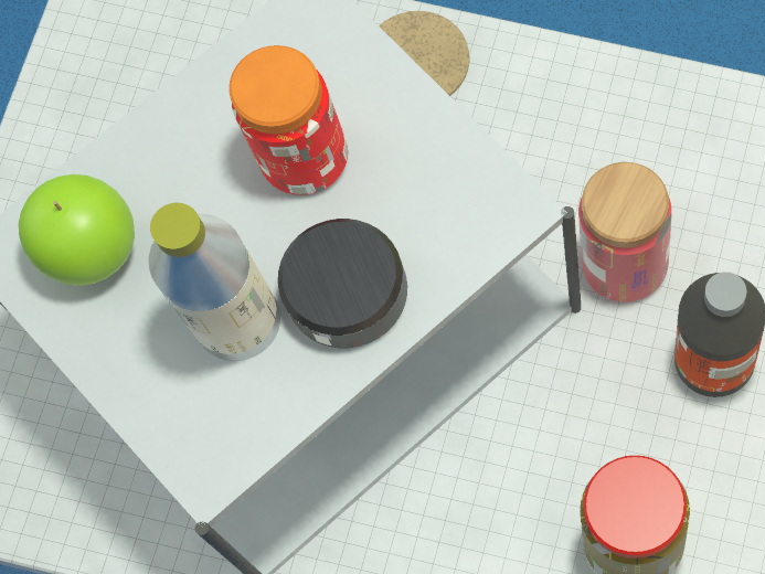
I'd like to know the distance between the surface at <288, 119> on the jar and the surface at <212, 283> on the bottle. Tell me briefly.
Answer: About 13 cm, straight-line.
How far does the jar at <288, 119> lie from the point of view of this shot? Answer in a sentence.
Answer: It's 105 cm away.
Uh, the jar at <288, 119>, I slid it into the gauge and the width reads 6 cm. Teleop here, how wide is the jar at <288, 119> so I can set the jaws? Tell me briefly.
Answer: 6 cm, going by the figure you gave.
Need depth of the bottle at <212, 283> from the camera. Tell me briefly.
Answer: Depth: 98 cm.
